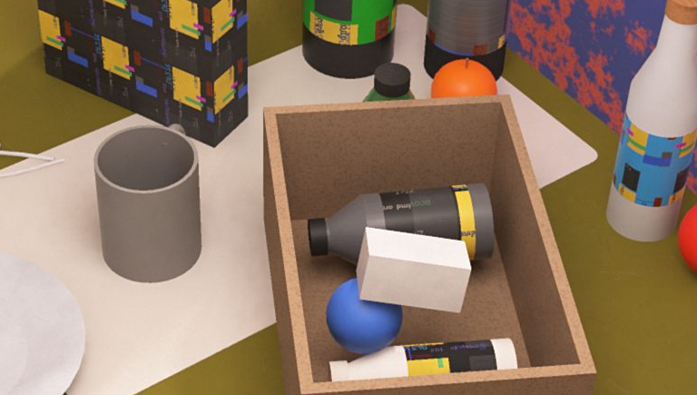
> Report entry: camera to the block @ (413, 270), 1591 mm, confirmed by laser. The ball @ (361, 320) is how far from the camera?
1616 mm.
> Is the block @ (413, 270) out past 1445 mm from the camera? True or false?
true
